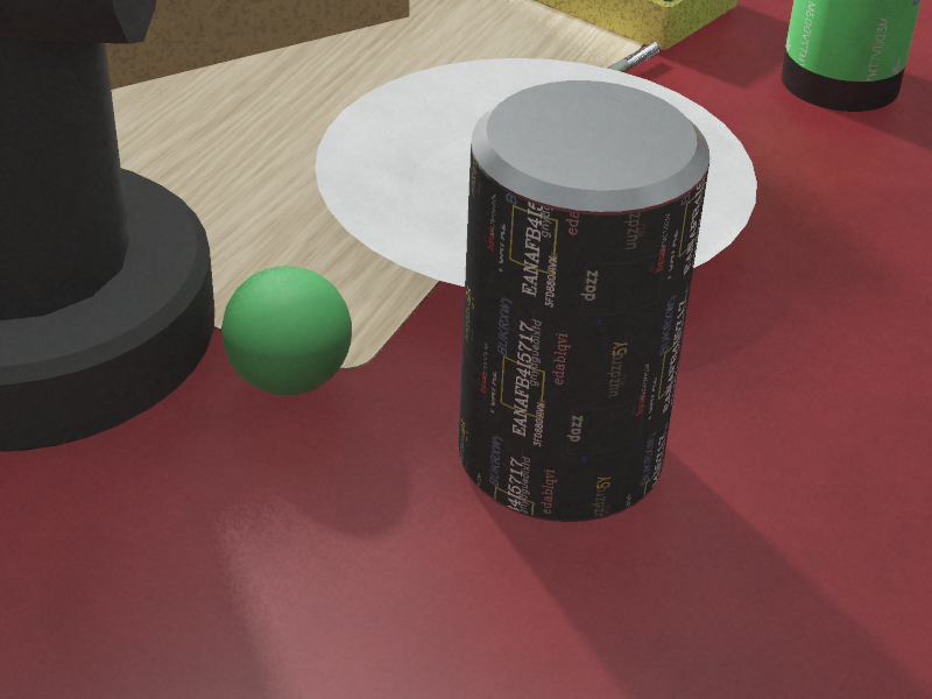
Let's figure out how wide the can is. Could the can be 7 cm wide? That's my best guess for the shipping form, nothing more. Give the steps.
Distance from the camera ≈ 45.2 cm
Opposite edges: (465, 296), (686, 305)
Size in pixels = √((686 - 465)² + (305 - 296)²) = 221 px
Focal length ≈ 1570 px
Real size = distance from the camera · size in pixels / focal length = 45.2 · 221 / 1570 = 6.4 cm
